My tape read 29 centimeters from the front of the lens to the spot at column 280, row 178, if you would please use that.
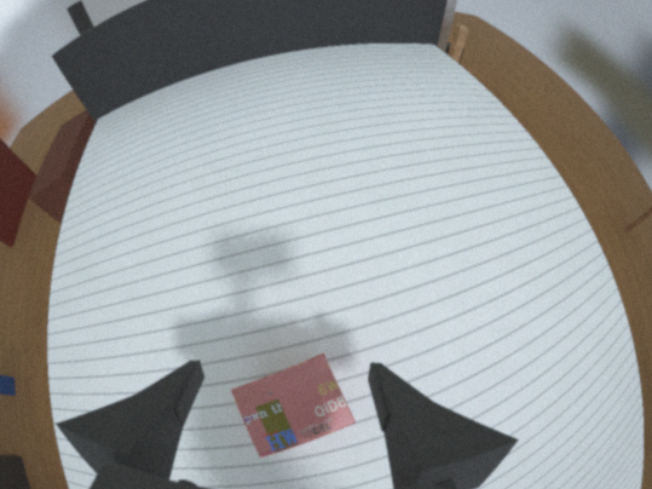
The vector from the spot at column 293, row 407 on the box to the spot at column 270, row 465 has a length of 9 centimeters.
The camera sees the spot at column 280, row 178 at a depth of 29 centimeters.
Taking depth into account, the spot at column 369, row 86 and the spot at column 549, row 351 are 43 centimeters apart.
